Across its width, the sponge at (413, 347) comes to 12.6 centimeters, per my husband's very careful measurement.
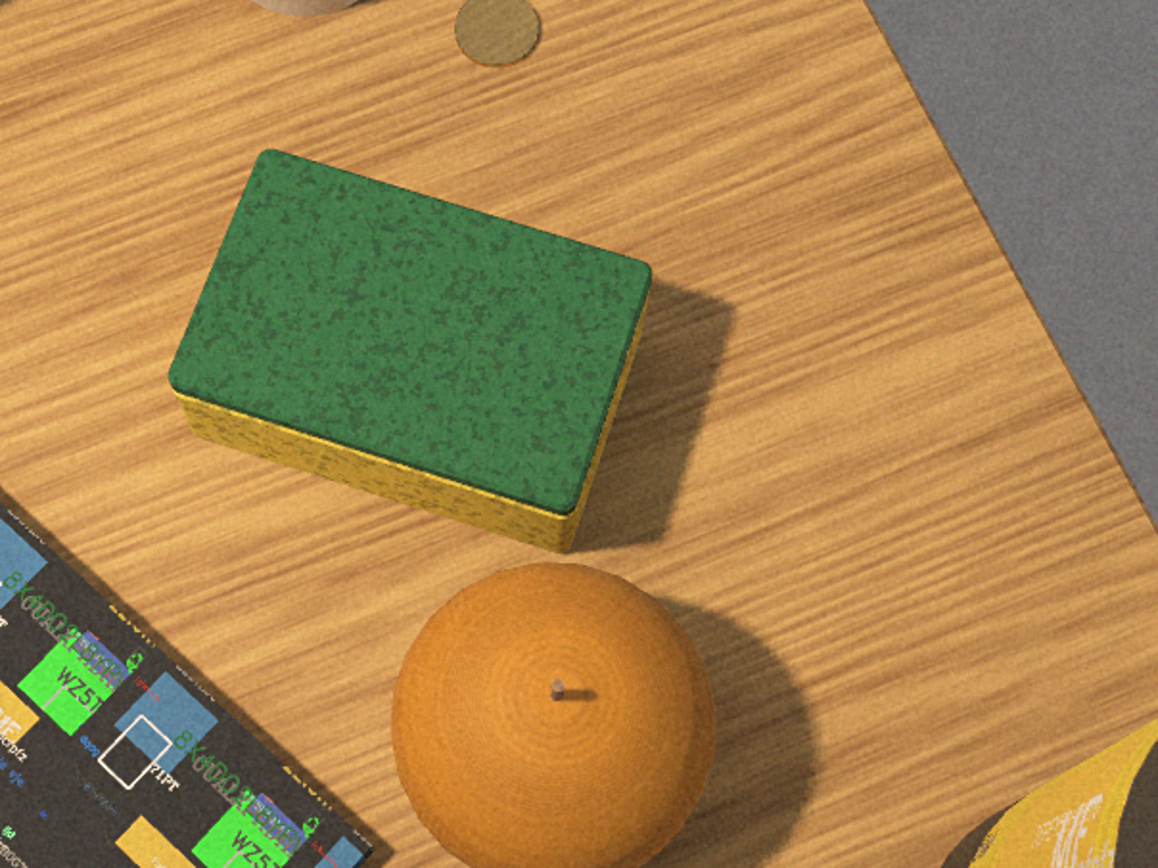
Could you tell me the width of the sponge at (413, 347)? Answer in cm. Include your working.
Actual size ≈ 12.6 cm (from the question)
Answer: 12.6 cm
